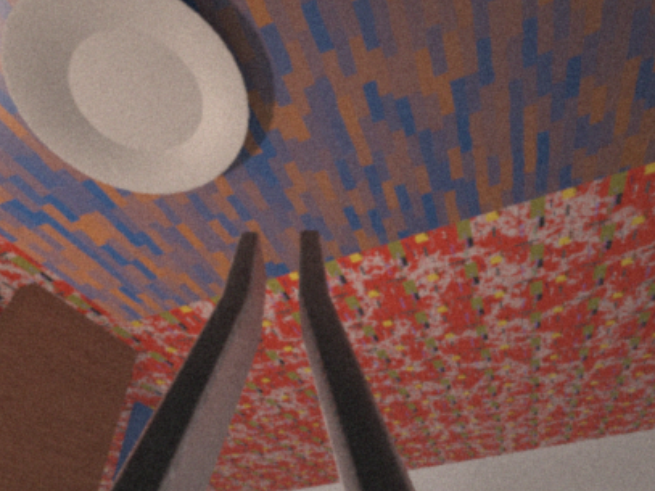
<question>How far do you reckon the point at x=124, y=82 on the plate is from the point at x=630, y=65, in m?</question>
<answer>0.504</answer>
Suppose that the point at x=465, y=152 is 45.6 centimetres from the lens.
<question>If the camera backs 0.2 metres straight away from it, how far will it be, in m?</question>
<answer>0.656</answer>
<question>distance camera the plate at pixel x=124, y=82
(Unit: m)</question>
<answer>0.355</answer>
